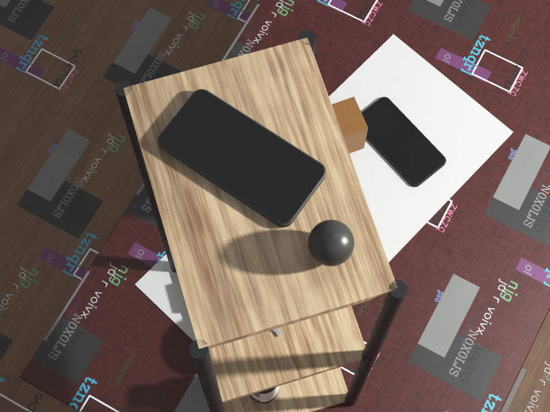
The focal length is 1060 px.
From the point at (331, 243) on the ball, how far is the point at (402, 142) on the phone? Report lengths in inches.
30.7 inches
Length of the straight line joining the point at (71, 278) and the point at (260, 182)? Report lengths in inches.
60.5 inches
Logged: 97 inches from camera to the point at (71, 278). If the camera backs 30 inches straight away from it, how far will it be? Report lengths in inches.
127 inches
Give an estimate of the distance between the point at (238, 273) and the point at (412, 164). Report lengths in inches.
29.9 inches
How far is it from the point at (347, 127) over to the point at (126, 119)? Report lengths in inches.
23.4 inches
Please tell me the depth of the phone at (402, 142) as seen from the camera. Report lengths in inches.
67.1 inches
